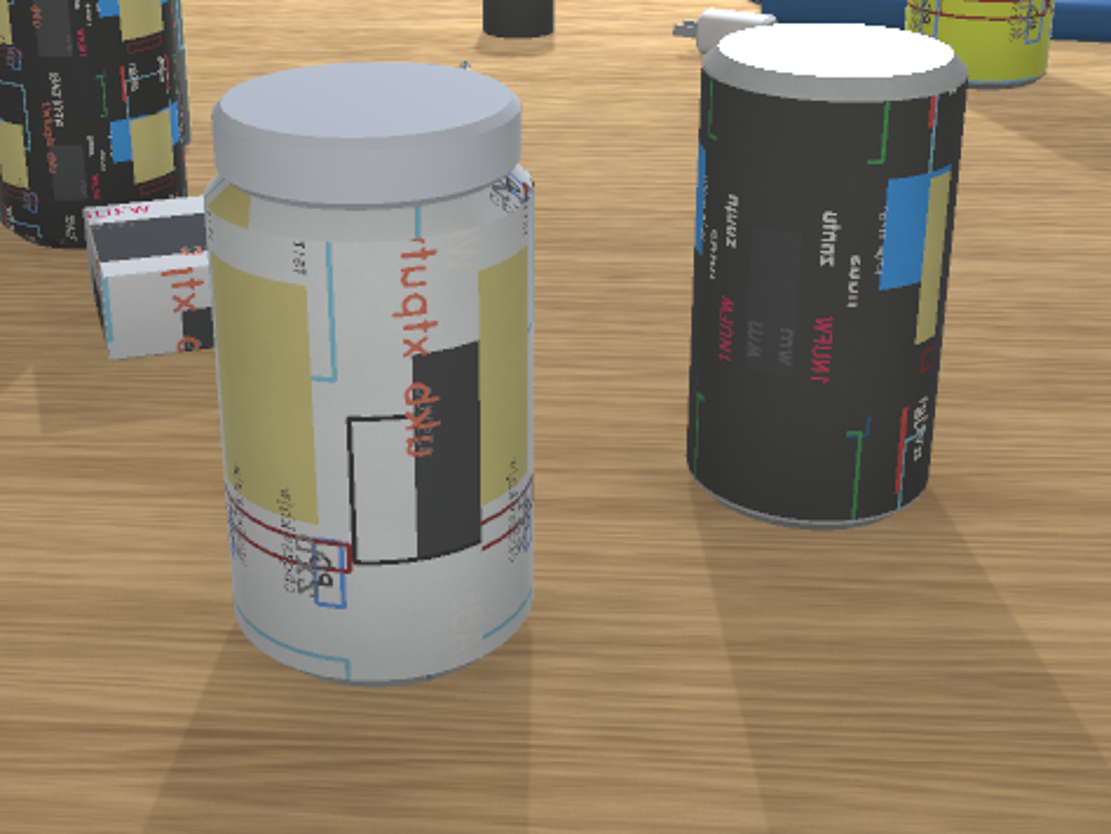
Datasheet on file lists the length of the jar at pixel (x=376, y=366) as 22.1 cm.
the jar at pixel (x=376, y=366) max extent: 22.1 cm.
